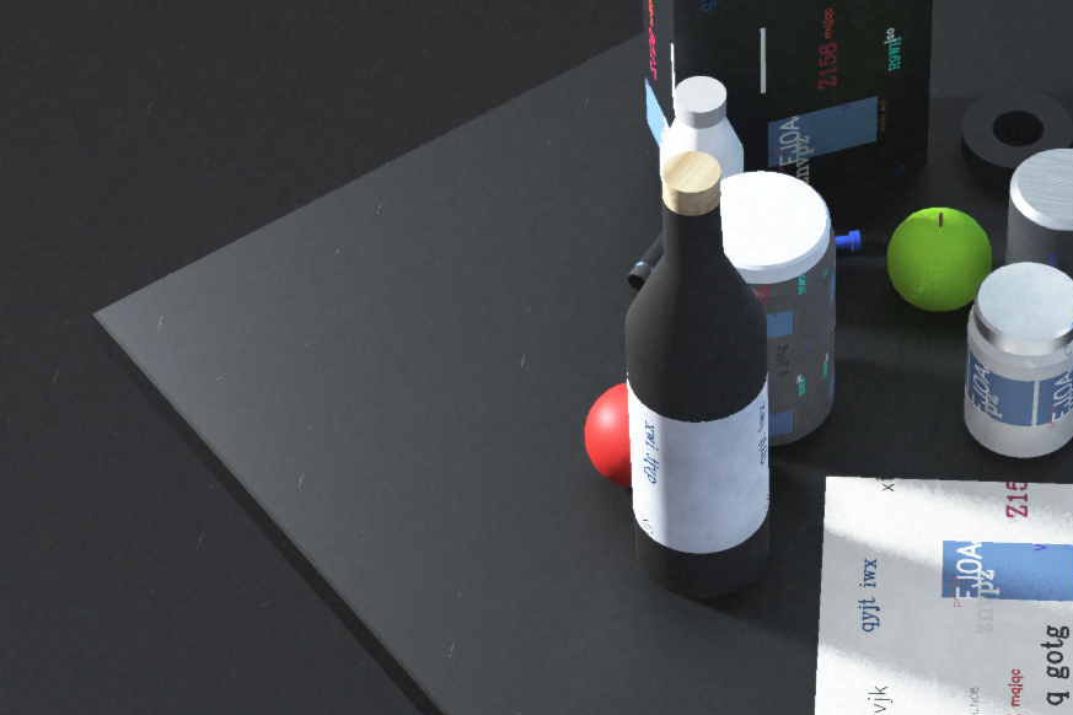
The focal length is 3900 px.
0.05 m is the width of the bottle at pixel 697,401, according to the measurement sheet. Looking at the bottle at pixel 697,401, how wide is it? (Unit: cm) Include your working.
Actual span ~ 5.0 cm (from the question)
No estimate is needed, so the answer is 5.0 cm.
